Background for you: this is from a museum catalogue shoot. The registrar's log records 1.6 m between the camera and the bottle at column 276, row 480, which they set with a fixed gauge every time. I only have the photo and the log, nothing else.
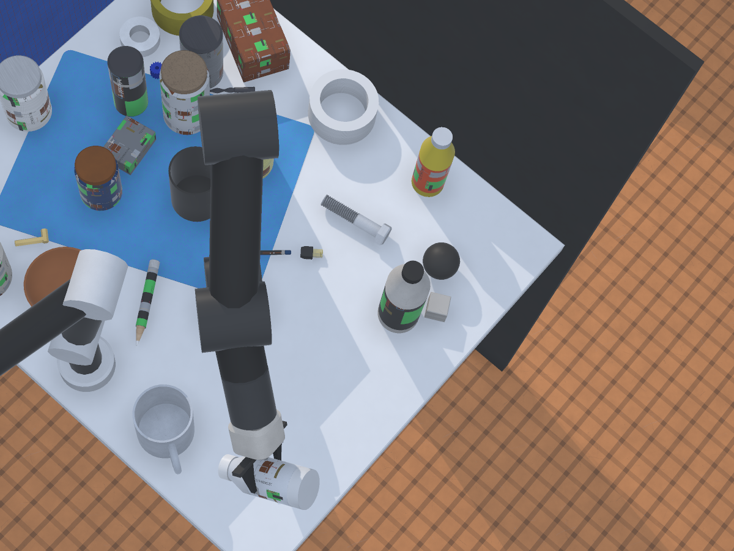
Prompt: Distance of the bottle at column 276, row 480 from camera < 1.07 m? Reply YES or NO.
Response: NO

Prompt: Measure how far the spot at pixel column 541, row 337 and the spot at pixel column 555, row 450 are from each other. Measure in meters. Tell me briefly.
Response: 0.27 m

